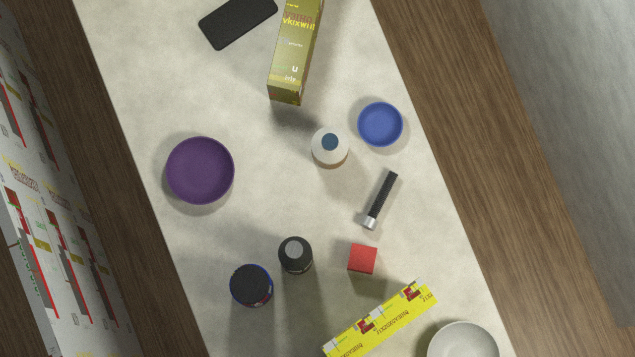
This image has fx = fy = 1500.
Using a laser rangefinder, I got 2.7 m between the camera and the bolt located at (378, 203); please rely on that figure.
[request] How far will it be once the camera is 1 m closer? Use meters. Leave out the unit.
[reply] 1.7
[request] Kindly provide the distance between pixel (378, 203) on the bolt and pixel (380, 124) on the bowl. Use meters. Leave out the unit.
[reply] 0.15
